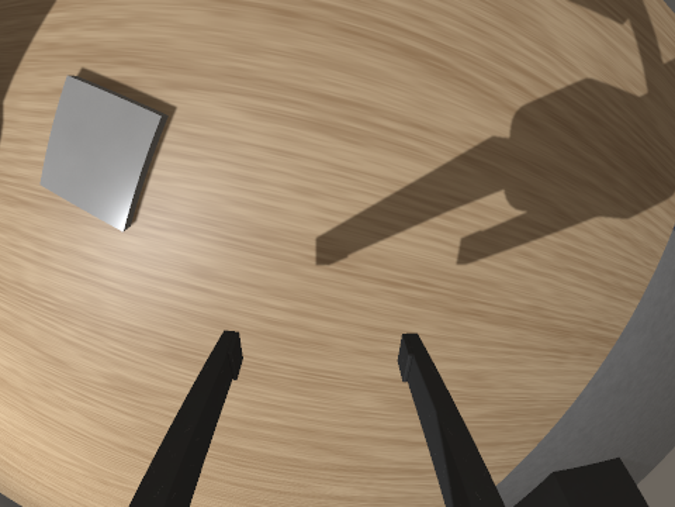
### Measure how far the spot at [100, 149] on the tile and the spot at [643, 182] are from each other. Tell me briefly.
I'd say 13.8 inches.

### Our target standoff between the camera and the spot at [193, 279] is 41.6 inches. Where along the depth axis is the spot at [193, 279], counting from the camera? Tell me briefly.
I'd estimate 7.4 inches.

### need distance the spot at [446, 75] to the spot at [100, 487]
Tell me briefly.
The distance is about 22.5 inches.

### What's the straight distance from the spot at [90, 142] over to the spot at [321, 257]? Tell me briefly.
Looks like 5.7 inches.

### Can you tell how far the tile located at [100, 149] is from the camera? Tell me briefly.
The tile located at [100, 149] sits about 5.7 inches away.

